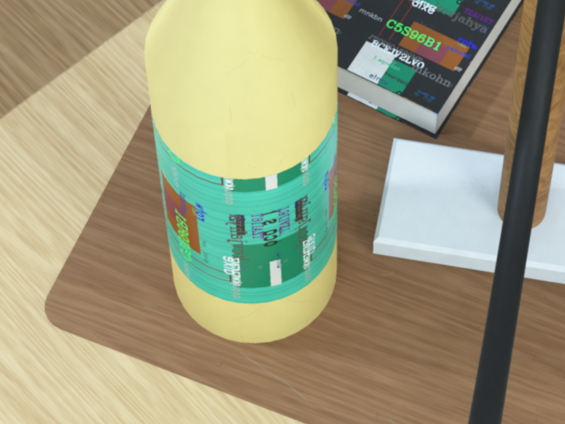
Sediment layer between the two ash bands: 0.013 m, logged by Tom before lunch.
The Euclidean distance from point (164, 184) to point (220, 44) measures 0.119 m.
